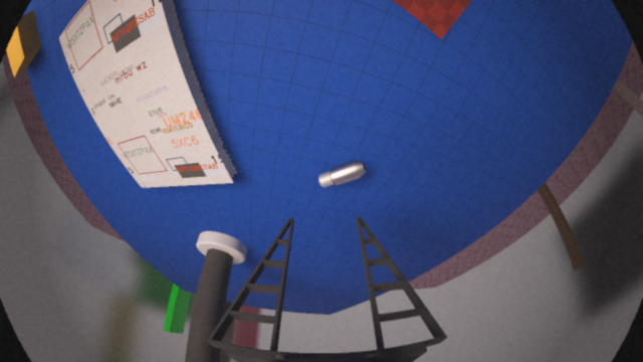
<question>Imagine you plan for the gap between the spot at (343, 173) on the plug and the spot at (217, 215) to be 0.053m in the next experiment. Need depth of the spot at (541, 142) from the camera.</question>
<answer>About 0.154m</answer>
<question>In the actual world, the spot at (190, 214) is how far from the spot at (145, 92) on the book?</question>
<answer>About 0.201m</answer>
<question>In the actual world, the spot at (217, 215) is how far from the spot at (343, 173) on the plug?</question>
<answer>About 0.19m</answer>
